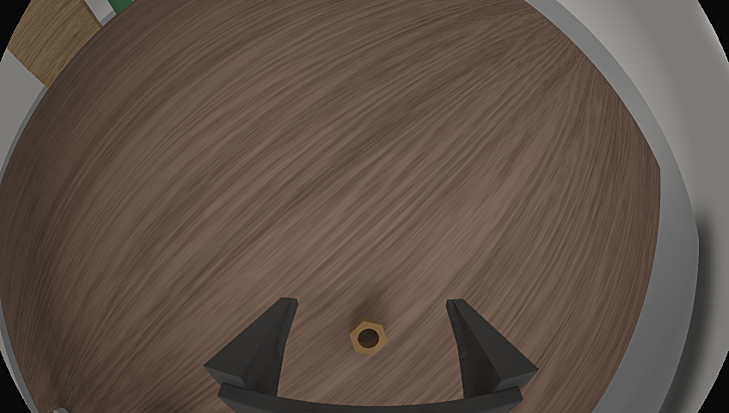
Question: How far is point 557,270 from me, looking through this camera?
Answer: In camera coordinates, point 557,270 has a depth of 0.155 meters.

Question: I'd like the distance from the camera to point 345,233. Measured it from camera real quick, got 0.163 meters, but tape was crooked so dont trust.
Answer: Relative to the camera, point 345,233 sits at a depth of 0.148 meters.

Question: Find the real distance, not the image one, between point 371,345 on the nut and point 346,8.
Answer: The vector from point 371,345 on the nut to point 346,8 has a length of 0.313 meters.

